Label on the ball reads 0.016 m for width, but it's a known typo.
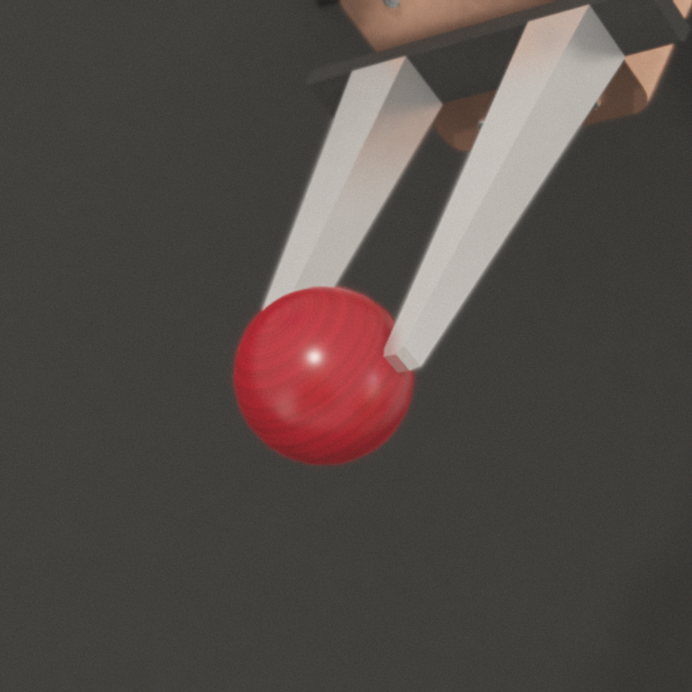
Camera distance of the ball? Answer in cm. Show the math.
True size ≈ 3.4 cm
Opposite edges: (240, 406), (383, 353)
Apparent size = √((383 − 240)² + (406 − 353)²) = 153 px
Focal length ≈ 2180 px
Distance from the camera = focal length × true size / apparent size = 2180 × 3.4 / 153 = 48.4 cm
